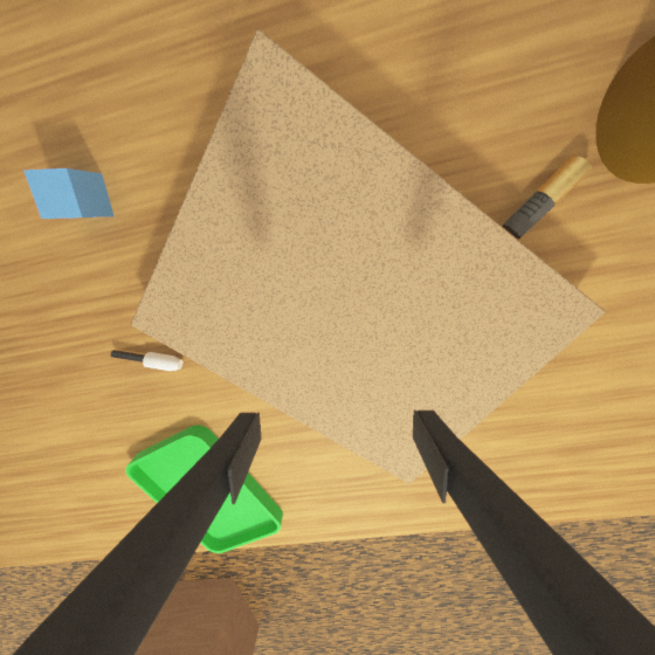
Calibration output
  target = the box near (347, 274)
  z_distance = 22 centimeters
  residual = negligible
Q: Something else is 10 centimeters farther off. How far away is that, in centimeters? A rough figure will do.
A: 32 centimeters
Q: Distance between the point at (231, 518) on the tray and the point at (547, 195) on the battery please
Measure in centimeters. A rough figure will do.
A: 49 centimeters
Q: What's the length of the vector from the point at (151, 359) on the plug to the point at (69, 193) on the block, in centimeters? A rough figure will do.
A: 15 centimeters
